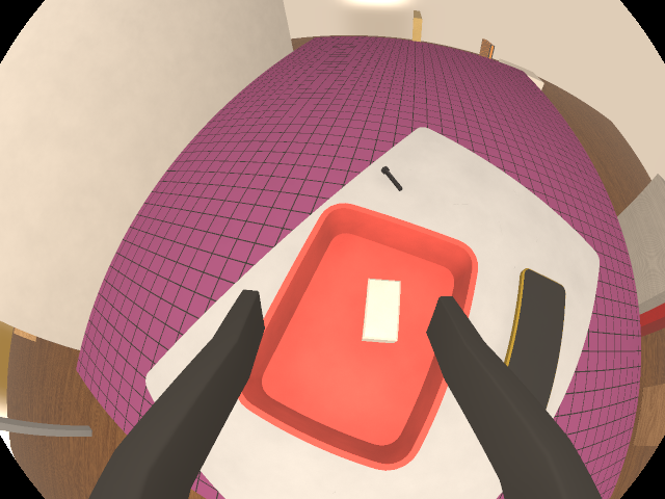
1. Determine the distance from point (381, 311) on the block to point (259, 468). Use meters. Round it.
0.18
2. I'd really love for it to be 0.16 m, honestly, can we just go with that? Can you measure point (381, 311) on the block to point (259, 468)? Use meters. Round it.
0.18
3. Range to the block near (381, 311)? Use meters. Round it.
0.17
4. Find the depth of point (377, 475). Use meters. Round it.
0.13
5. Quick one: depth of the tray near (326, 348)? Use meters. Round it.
0.19
